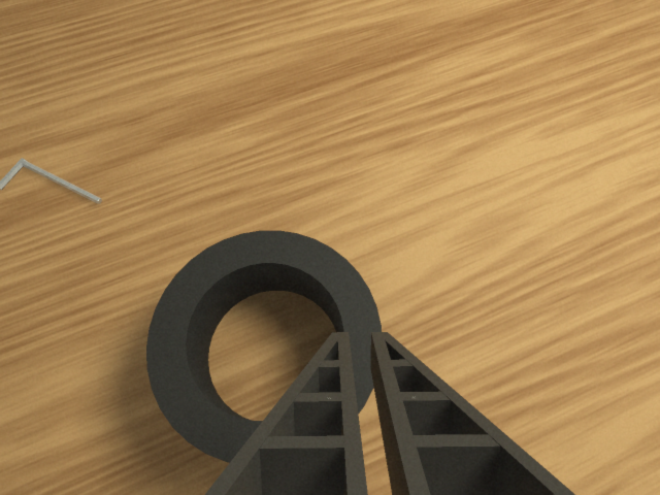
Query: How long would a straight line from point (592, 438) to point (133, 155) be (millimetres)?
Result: 332
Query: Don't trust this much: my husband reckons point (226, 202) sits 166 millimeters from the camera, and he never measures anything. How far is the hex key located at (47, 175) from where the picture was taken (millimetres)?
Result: 301
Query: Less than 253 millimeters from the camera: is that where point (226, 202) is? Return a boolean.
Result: False
